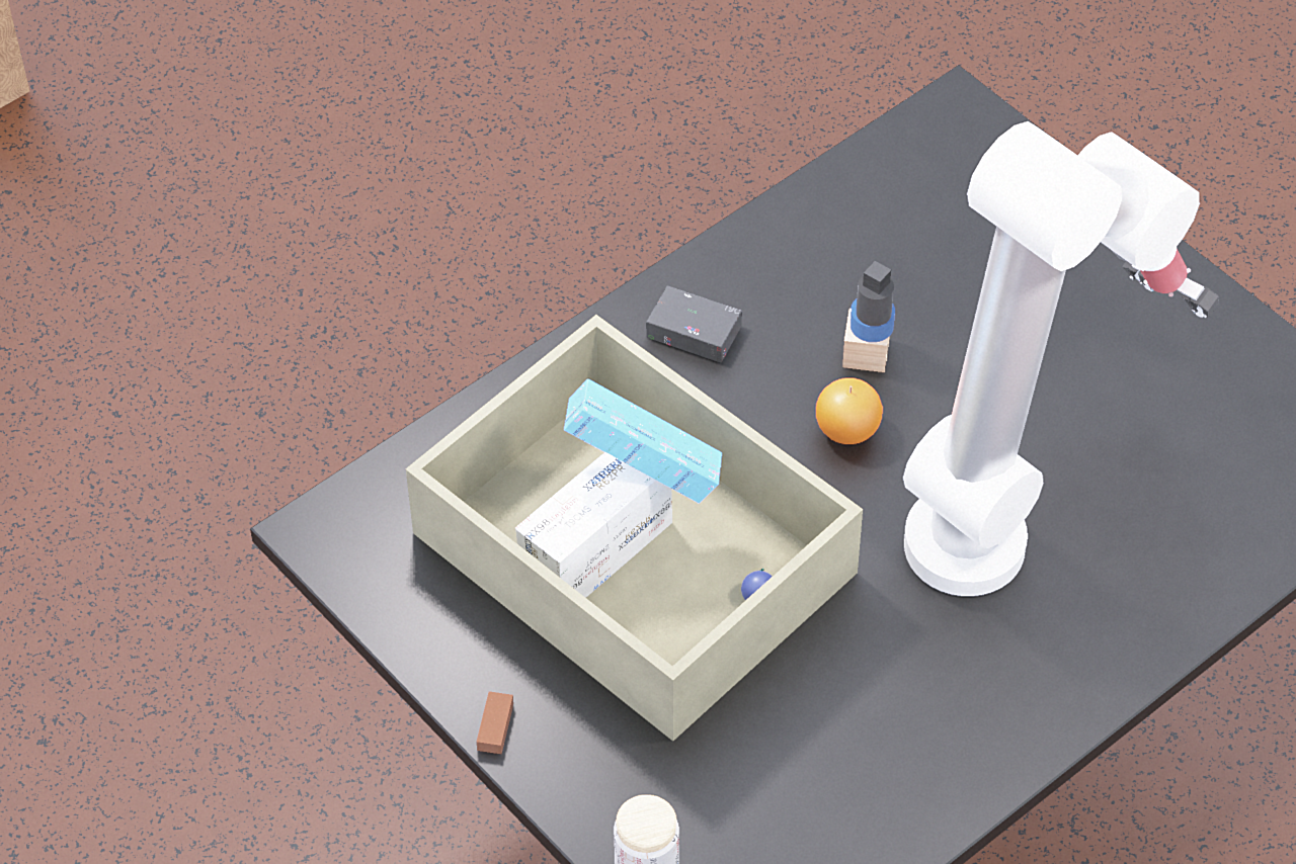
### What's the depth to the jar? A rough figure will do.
about 304 cm

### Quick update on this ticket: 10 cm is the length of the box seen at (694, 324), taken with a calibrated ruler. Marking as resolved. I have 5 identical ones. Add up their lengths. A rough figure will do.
50 cm

